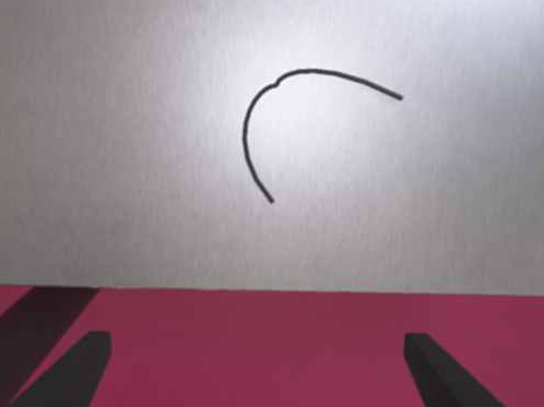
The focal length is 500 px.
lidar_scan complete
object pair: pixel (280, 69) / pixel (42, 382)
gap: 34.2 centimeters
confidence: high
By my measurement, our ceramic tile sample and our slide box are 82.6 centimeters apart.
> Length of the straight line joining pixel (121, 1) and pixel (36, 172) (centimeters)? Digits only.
16.5
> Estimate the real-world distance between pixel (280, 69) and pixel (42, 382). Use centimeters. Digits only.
34.2
